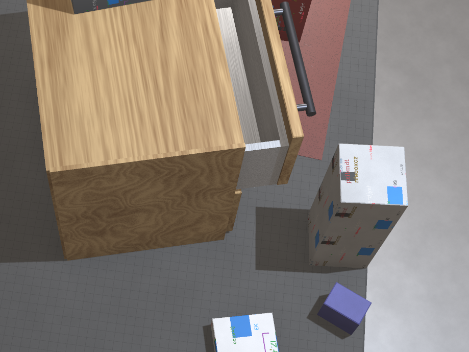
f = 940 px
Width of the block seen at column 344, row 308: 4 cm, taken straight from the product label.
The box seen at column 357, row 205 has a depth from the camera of 85 cm.
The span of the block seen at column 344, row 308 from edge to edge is 4 cm.
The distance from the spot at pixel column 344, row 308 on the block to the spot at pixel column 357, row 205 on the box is 14 cm.
